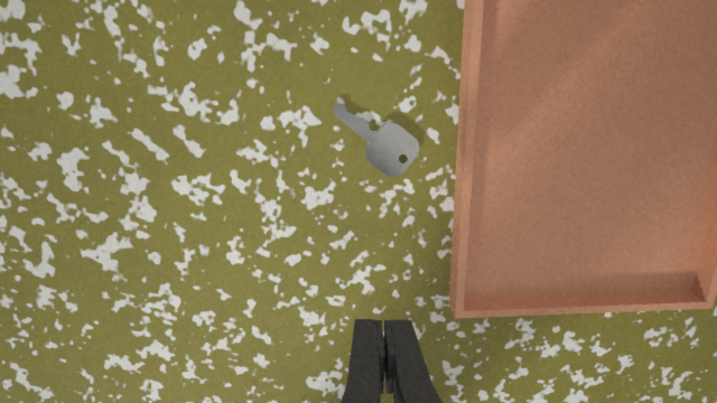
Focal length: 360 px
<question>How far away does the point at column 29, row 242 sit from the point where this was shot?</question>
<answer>0.168 meters</answer>
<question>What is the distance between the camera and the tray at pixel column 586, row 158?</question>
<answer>0.16 meters</answer>
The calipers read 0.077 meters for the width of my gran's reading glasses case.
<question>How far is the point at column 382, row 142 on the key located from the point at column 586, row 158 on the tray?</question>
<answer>0.091 meters</answer>
